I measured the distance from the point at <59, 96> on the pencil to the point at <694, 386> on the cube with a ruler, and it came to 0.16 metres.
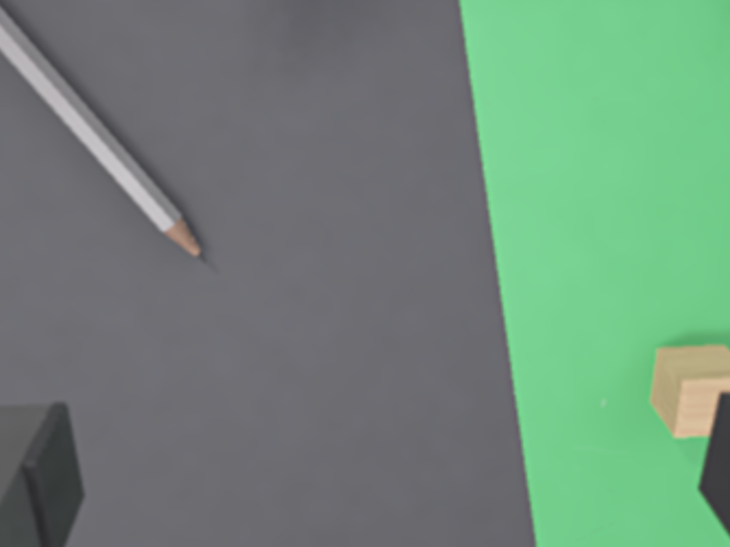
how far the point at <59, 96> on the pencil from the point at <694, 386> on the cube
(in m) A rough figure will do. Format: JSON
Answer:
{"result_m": 0.16}
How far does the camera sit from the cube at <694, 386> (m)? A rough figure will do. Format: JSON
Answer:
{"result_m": 0.19}
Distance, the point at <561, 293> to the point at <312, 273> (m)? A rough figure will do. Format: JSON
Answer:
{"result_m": 0.06}
